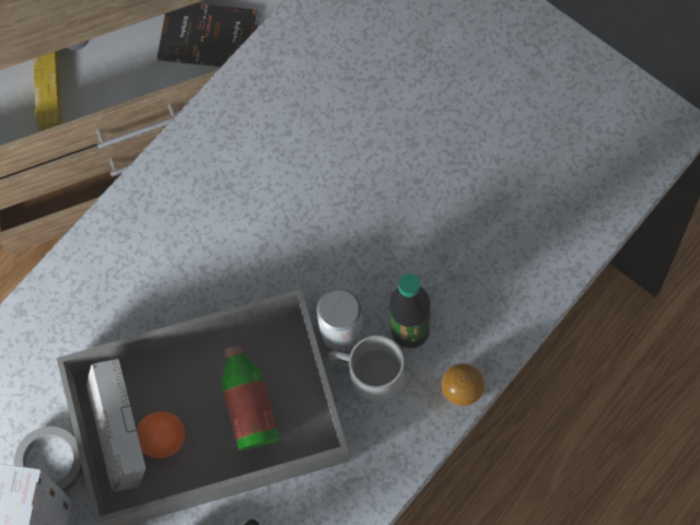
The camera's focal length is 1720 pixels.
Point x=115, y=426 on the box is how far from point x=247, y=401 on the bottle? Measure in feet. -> 0.6
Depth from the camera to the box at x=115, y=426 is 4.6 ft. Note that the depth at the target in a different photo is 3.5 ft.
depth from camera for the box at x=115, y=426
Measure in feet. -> 4.6
